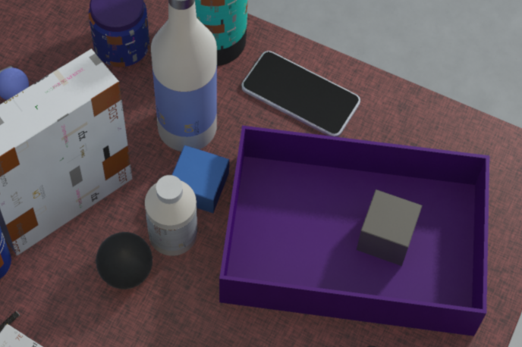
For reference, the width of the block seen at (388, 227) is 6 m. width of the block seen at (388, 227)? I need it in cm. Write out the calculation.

6 m can't be right, so I'll go by the picture.
Depth ≈ 139.5 cm
Opposite edges: (365, 219), (411, 235)
Size in the image = √((411 - 365)² + (235 - 219)²) = 49 px
Focal length ≈ 1190 px
True size = depth · size in the image / focal length = 139.5 · 49 / 1190 = 5.7 cm
